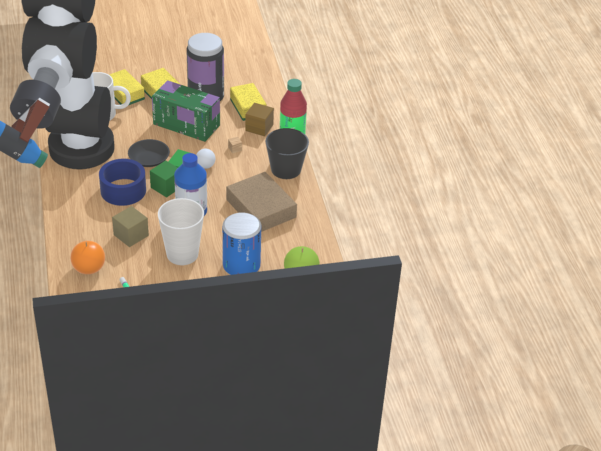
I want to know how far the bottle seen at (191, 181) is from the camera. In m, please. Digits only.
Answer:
2.36
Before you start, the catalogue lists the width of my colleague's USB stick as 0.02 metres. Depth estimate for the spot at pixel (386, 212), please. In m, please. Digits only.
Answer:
3.48
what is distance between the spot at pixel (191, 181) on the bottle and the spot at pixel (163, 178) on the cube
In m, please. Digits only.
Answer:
0.11
